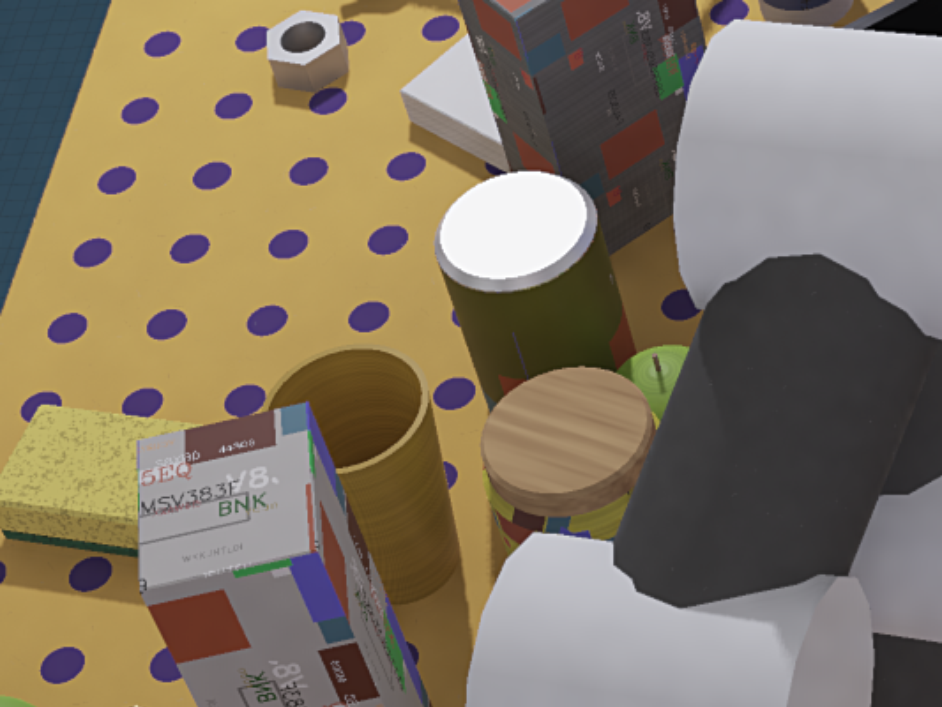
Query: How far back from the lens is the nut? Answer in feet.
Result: Approximately 5.3 feet.
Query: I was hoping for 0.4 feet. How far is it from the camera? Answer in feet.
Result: Approximately 5.3 feet.
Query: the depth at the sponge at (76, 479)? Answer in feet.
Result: Approximately 4.7 feet.
